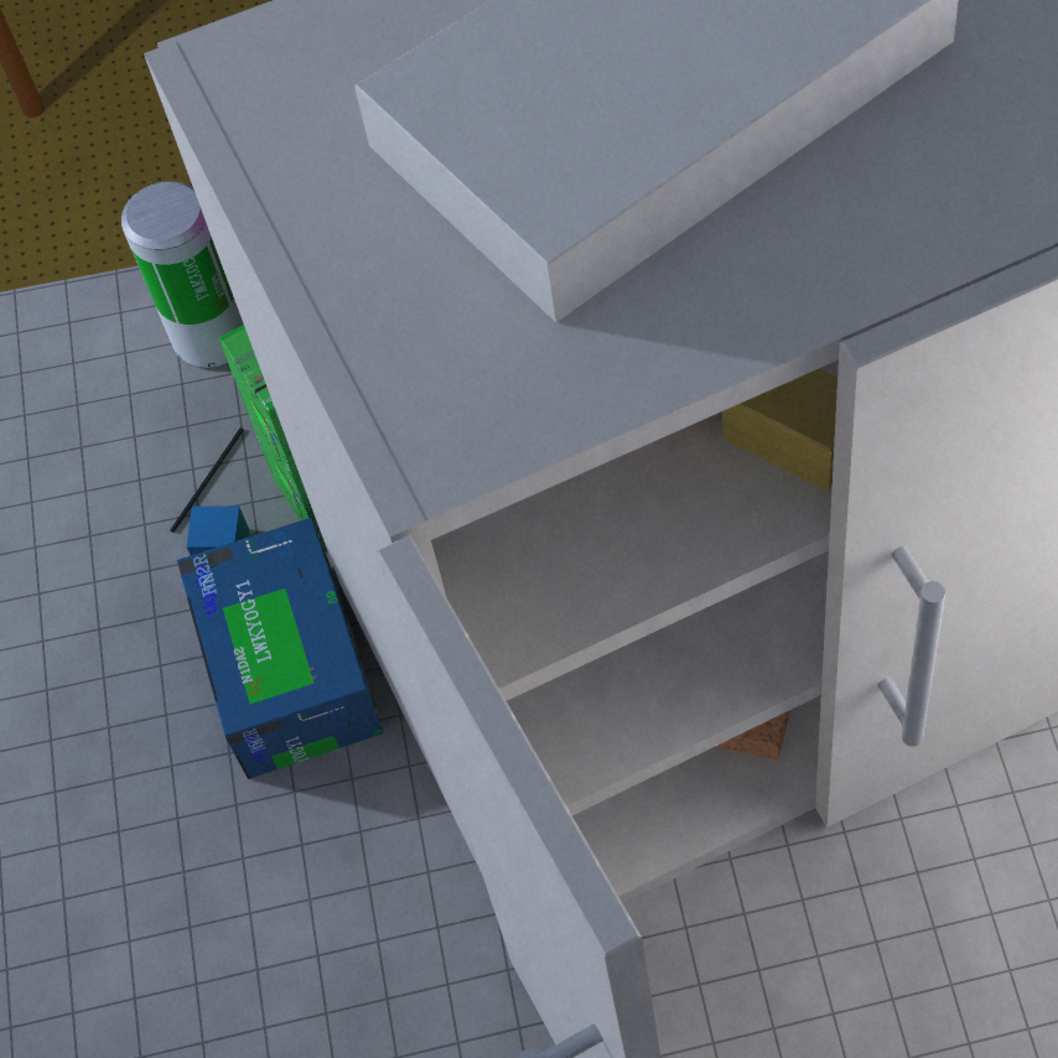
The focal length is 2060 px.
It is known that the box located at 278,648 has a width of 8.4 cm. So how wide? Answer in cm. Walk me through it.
Physical size = 8.4 cm (given)
There's nothing to calculate: the width is 8.4 cm.
